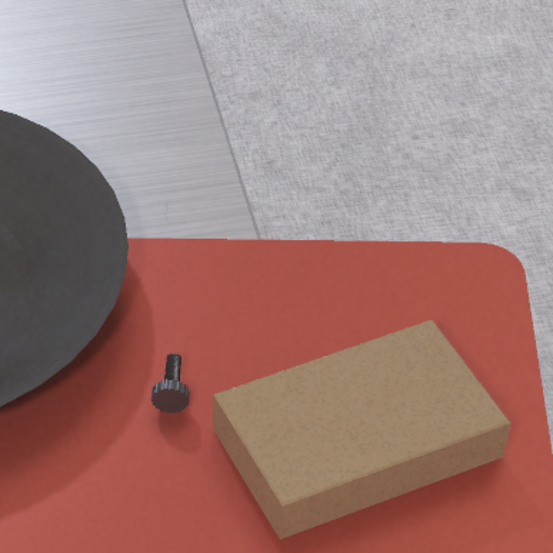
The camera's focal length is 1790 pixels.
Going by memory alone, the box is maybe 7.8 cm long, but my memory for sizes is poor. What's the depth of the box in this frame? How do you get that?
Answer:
True span ≈ 9.4 cm
Edge pixels: (239, 469), (477, 381)
Span in the image = √((477 − 239)² + (469 − 381)²) = 254 px
Depth = focal length × true span / span in the image = 1790 × 9.4 / 254 = 66.2 cm
